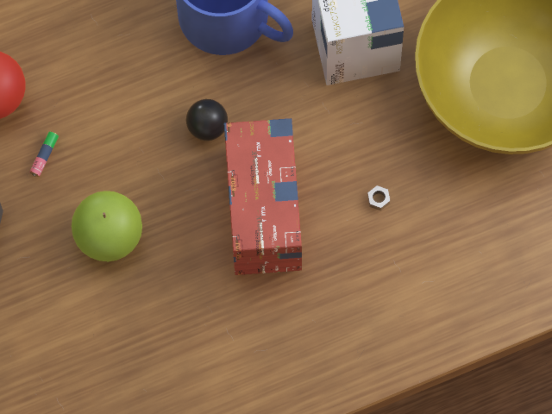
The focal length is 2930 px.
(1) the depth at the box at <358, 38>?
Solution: 2.7 meters
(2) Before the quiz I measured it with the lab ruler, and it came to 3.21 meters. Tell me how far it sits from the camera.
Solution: 3.21 meters
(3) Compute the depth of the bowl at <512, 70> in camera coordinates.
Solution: 3.34 meters
